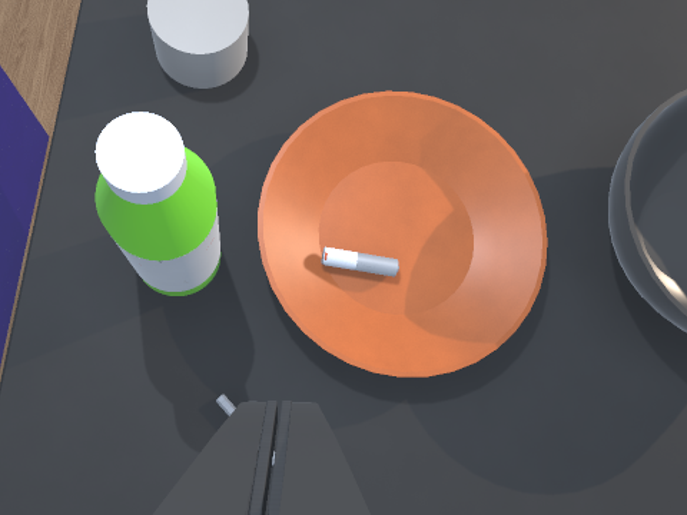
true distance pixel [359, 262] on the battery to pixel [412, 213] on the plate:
0.05 meters.
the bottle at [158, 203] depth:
0.23 meters.
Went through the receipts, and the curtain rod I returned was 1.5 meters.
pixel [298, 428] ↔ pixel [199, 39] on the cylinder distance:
0.29 meters.
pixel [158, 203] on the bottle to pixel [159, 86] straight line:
0.18 meters.
